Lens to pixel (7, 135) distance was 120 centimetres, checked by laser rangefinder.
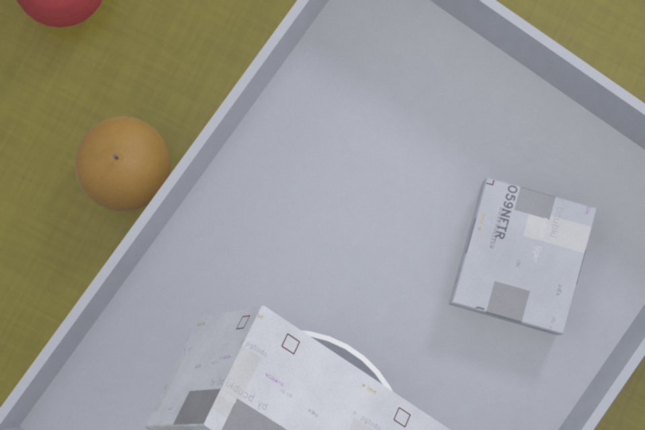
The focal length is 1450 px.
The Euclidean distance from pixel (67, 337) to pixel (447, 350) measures 30.5 centimetres.
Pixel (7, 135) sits 120 centimetres from the camera.
